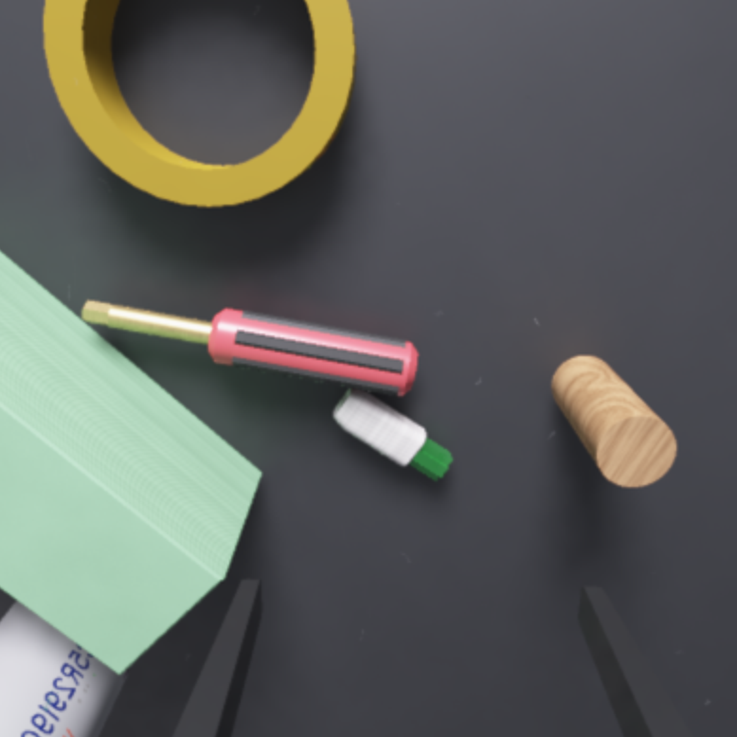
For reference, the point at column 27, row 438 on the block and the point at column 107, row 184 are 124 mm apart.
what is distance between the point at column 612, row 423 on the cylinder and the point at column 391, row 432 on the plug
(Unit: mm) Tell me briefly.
Straight line: 108 mm.
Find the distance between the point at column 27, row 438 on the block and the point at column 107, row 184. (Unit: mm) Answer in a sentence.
It's 124 mm.
